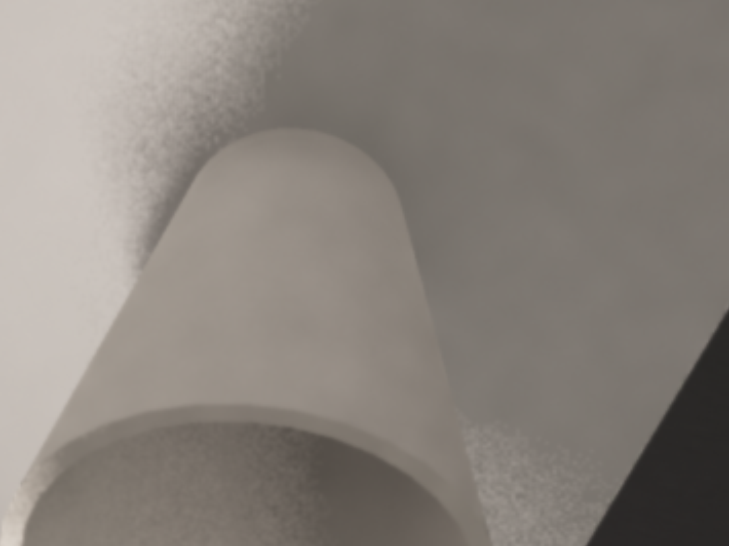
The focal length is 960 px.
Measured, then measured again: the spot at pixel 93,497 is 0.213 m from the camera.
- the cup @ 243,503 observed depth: 0.247 m
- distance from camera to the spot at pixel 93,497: 0.213 m
